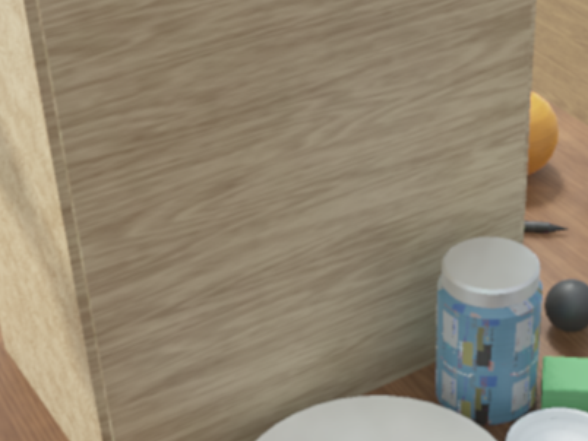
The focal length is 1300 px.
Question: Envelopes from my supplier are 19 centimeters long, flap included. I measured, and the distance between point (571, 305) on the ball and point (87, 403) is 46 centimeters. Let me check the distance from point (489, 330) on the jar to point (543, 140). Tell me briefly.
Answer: 41.9 centimeters

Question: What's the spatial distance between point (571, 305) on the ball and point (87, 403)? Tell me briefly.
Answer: No need to estimate: it's 46 centimeters.

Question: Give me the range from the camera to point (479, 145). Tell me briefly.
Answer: 111.9 centimeters.

